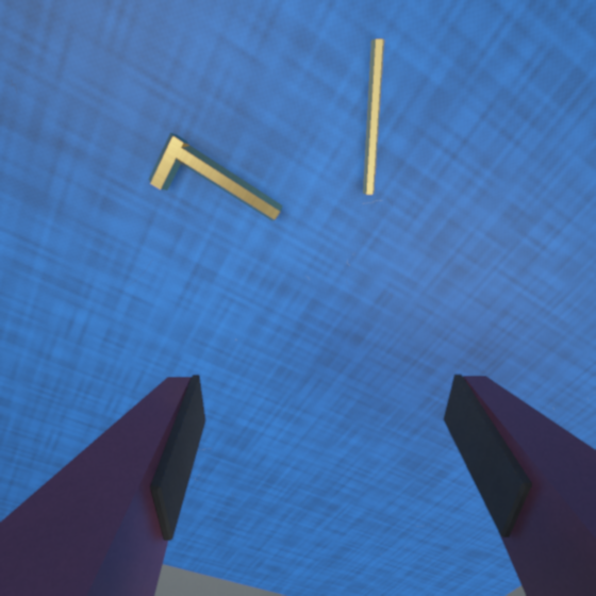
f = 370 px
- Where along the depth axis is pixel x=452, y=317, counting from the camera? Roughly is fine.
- roughly 18 centimetres
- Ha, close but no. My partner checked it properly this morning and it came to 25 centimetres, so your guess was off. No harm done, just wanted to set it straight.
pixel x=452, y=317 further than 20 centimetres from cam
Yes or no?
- yes
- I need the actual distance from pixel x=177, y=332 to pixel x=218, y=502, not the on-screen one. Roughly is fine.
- roughly 18 centimetres
